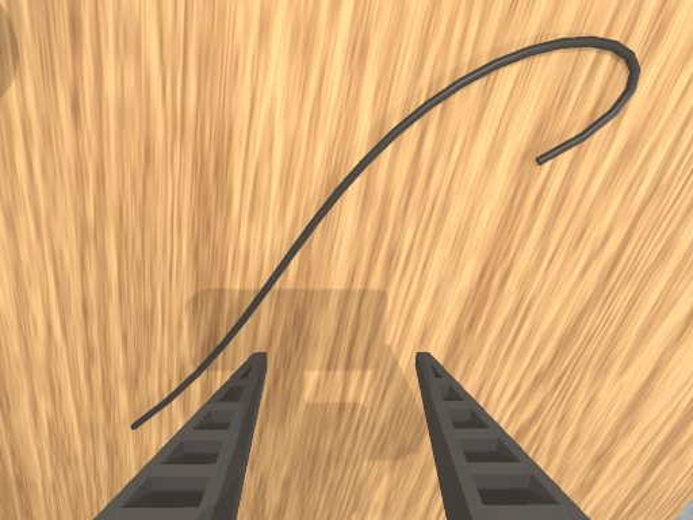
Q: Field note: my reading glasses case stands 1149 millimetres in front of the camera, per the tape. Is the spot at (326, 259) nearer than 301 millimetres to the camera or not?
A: yes
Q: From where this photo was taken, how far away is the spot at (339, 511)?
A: 279 millimetres
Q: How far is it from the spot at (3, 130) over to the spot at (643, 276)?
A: 291 millimetres
